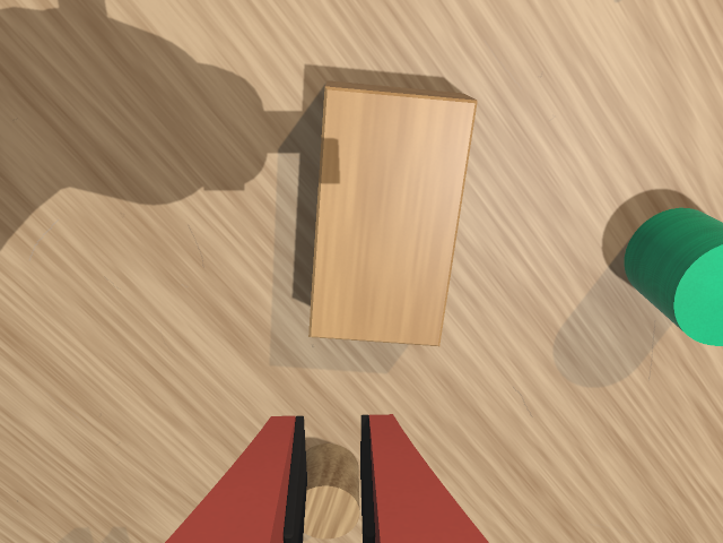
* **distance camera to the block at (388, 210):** 21.6 centimetres
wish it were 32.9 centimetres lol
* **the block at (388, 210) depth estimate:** 21.6 centimetres
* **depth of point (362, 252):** 22.1 centimetres
